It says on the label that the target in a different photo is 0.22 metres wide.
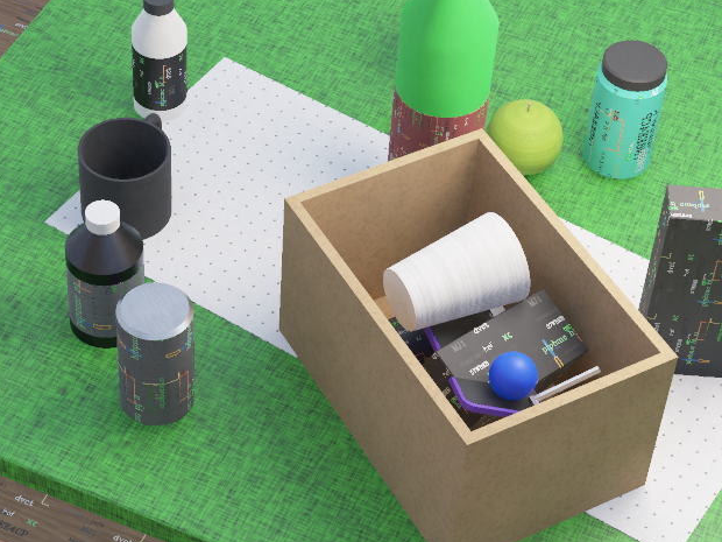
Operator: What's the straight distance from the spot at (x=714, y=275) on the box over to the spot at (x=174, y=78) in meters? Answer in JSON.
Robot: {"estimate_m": 0.58}
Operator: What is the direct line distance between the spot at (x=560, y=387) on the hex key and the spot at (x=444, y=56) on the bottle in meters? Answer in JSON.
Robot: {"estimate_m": 0.32}
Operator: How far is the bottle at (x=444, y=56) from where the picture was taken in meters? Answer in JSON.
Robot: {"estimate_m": 1.8}
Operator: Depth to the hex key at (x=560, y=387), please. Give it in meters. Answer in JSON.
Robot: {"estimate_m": 1.68}
